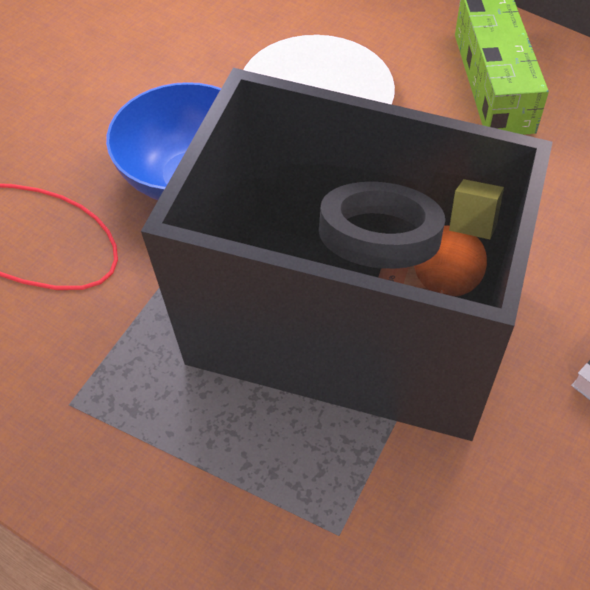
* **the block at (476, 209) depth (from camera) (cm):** 71.4
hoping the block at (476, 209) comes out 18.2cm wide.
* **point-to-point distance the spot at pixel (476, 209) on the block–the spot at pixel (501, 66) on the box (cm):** 34.4
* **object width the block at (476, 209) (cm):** 4.1
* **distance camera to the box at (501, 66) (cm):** 98.4
